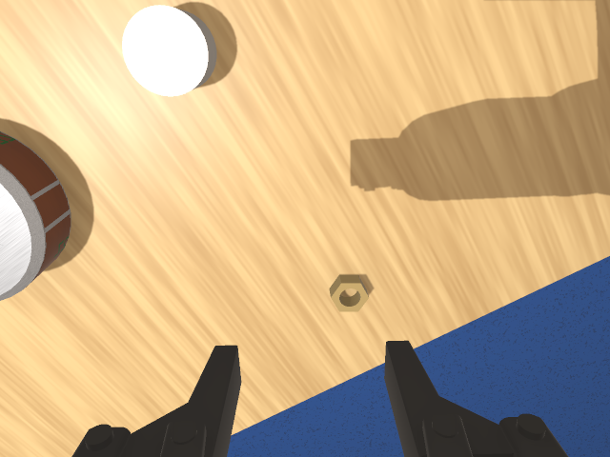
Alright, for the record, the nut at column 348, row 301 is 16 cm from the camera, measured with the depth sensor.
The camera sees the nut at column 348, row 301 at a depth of 16 cm.
